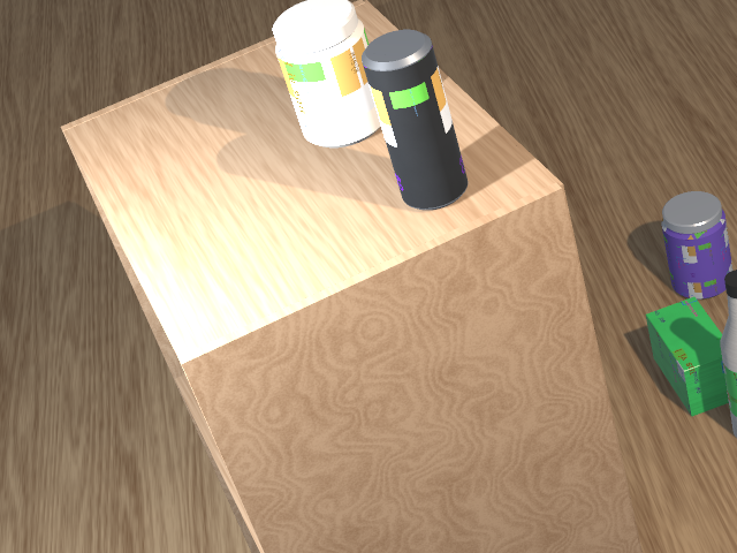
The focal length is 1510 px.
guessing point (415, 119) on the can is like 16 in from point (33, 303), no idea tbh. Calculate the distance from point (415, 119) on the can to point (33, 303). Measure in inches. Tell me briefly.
About 54.9 in apart.

